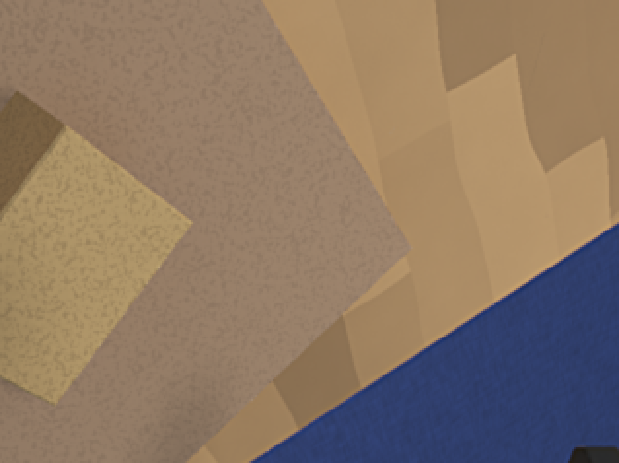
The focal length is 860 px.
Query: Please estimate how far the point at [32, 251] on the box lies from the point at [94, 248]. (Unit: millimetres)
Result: Approximately 16 mm.
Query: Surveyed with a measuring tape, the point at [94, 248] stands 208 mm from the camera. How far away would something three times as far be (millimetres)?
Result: That comes to 624 mm.
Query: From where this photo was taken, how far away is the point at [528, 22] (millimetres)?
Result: Depth: 353 mm.
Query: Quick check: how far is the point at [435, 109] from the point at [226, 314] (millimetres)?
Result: 117 mm
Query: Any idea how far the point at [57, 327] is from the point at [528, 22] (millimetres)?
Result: Straight line: 231 mm.
